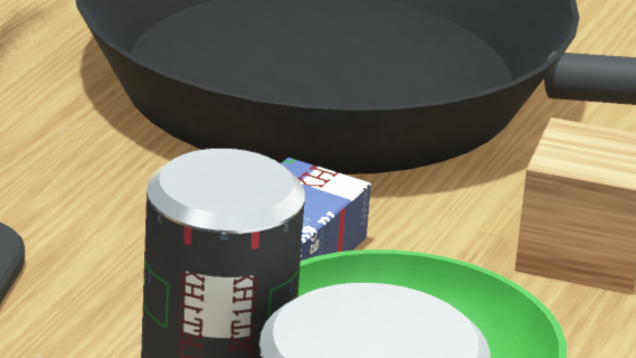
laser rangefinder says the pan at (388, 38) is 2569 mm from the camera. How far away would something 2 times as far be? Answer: 5138 mm
